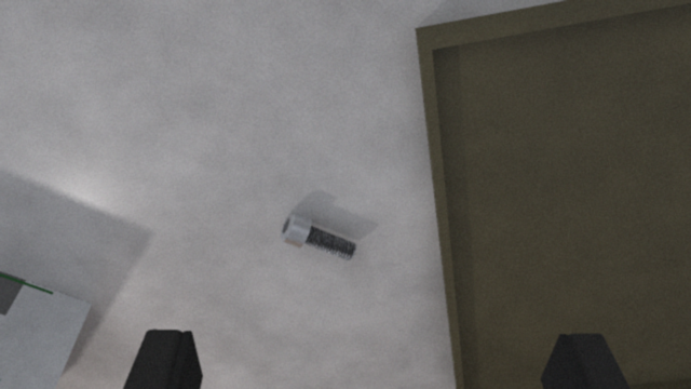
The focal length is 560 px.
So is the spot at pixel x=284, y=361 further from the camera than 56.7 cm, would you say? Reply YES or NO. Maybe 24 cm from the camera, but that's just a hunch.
NO
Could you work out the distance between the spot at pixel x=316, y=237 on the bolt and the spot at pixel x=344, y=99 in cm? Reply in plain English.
In the real scene, the spot at pixel x=316, y=237 on the bolt and the spot at pixel x=344, y=99 are separated by 7.2 cm, point to point.
